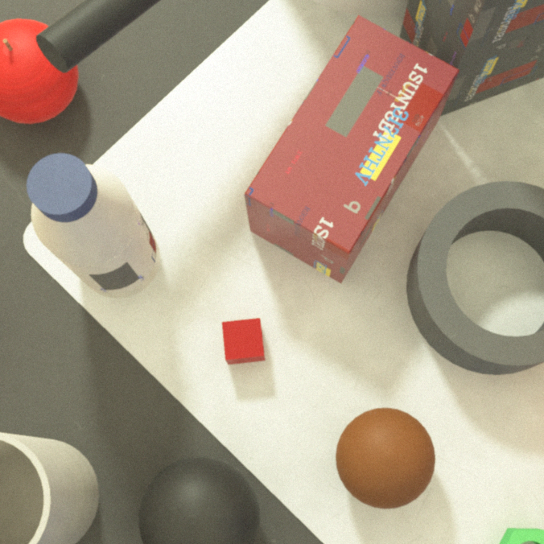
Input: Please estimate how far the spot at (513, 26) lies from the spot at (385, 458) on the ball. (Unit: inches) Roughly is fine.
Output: ~10 inches
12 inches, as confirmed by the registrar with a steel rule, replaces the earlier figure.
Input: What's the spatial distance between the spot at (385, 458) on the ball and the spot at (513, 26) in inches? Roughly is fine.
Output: 12 inches
